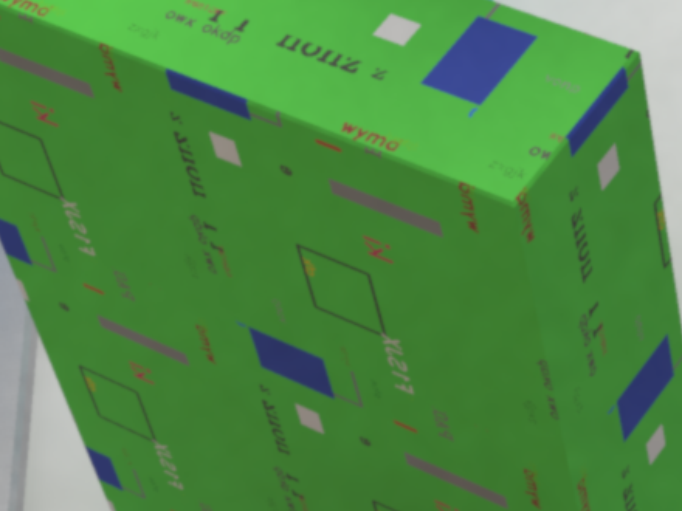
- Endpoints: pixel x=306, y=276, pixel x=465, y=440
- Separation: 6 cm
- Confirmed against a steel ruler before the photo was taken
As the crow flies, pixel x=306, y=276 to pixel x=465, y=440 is 6 cm.
